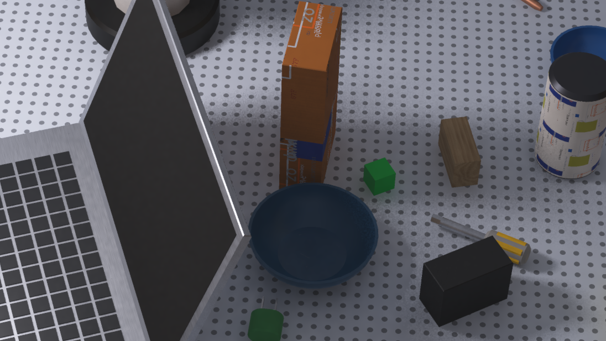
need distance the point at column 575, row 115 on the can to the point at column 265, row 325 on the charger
approx. 0.4 meters
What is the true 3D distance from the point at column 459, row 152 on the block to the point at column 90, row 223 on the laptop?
approx. 0.4 meters
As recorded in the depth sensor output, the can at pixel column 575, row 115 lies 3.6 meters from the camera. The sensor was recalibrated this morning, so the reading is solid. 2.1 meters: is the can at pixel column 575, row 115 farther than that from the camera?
yes
